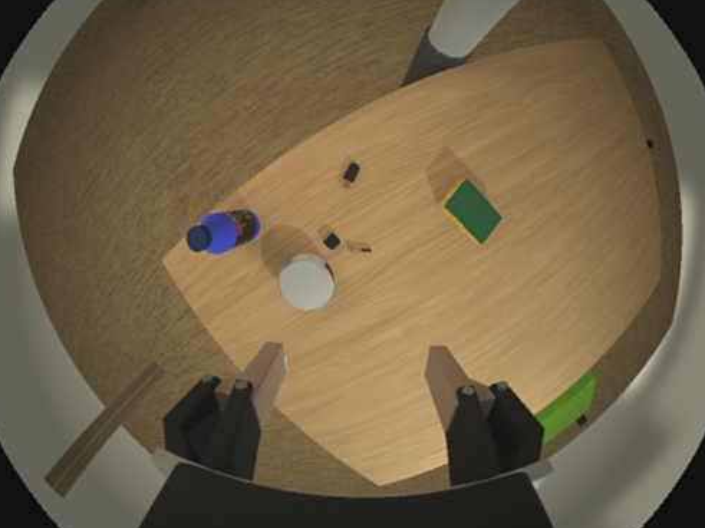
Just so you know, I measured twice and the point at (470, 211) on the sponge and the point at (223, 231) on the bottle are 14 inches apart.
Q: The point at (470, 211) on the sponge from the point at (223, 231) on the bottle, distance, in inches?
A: 14 inches
